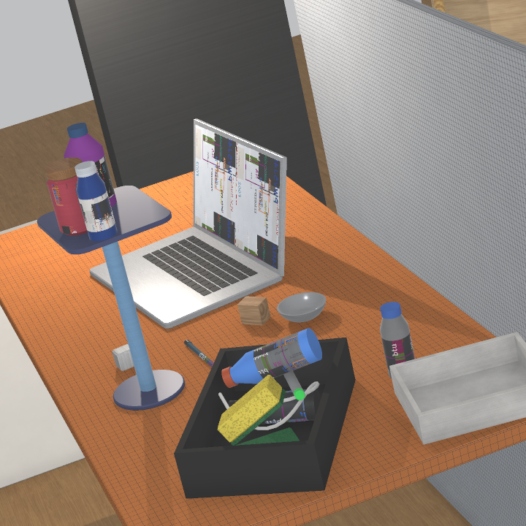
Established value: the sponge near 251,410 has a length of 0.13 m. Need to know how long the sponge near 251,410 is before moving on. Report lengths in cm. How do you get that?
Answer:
Actual size ≈ 13.0 cm, as given
So the length is 13.0 cm.
